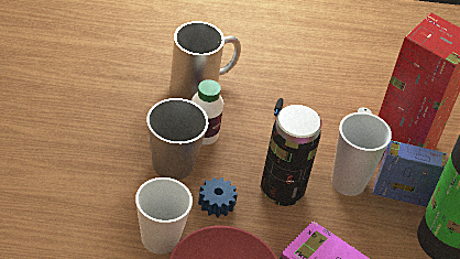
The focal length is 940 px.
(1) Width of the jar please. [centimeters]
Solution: ~5.7cm.
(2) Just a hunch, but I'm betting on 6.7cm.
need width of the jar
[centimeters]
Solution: ~5.7cm.
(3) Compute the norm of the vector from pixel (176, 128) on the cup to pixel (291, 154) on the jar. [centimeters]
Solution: ~18.3cm.
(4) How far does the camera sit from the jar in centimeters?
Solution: ~117.7cm.
